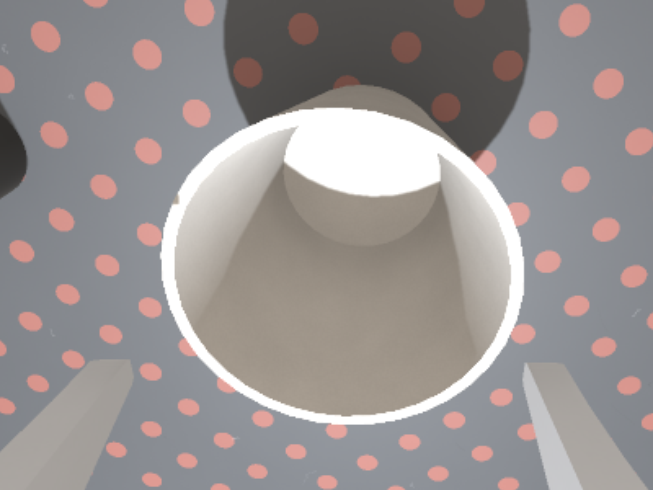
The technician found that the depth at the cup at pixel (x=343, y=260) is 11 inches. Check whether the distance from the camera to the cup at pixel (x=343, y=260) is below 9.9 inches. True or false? false
